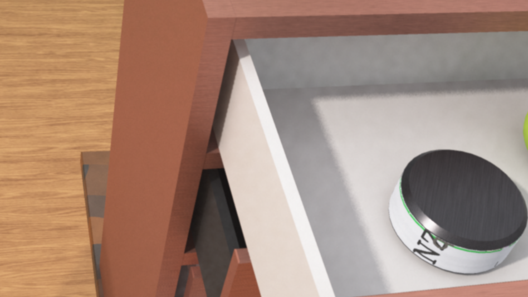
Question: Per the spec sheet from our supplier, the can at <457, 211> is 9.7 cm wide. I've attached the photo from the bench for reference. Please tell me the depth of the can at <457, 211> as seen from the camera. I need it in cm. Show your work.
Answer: Actual span ≈ 9.7 cm (as stated)
Edge pixels: (397, 181), (517, 241)
Span in the image = √((517 − 397)² + (241 − 181)²) = 134 px
Focal length ≈ 840 px
Depth = focal length × actual span ÷ span in the image = 840 × 9.7 ÷ 134 = 60.8 cm
